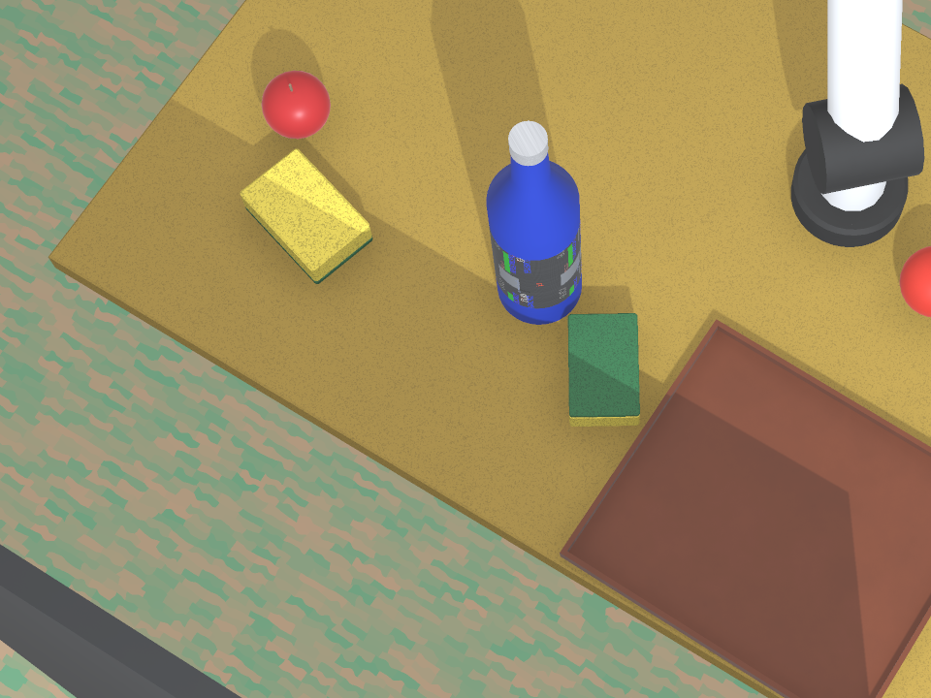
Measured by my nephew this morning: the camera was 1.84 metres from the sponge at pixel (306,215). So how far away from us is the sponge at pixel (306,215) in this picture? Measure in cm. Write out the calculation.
Depth = 184.0 cm, as given
There's nothing to calculate: the depth is 184.0 cm.
